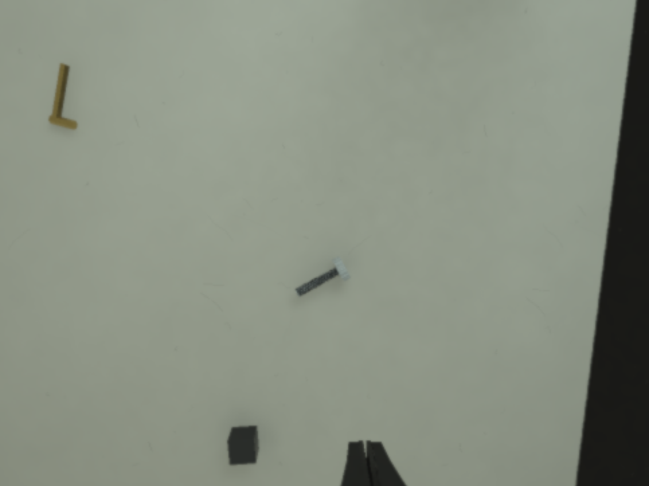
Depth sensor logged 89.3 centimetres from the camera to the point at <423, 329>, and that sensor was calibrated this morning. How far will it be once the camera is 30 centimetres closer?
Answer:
59.3 centimetres.
